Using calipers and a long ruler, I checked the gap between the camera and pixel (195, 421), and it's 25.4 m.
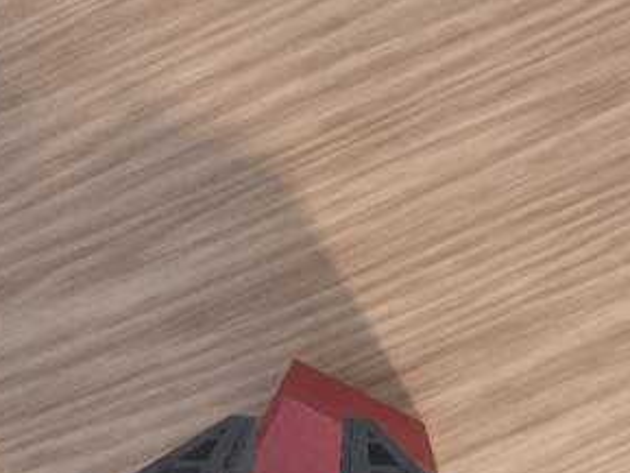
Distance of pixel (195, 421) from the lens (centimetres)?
It looks closer to 25.4cm, so I'd double-check that 25.4 m.
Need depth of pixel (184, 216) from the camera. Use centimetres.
about 24.7cm
